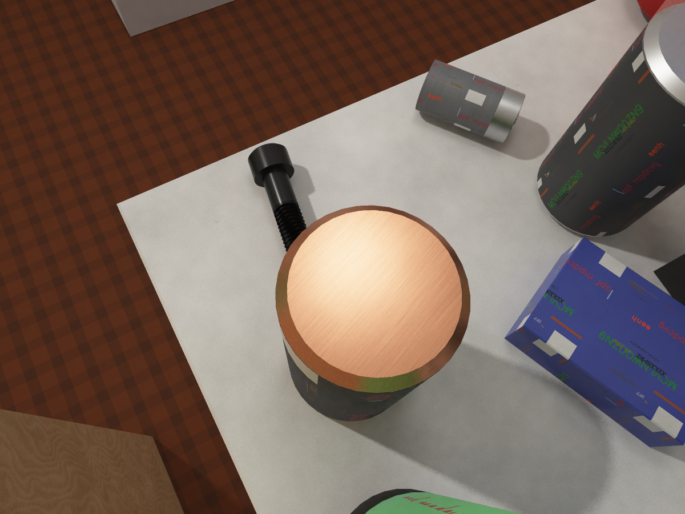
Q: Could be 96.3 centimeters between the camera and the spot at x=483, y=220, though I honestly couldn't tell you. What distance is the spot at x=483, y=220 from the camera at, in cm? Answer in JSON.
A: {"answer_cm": 32}
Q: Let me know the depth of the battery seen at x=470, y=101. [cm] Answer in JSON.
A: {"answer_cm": 31.7}
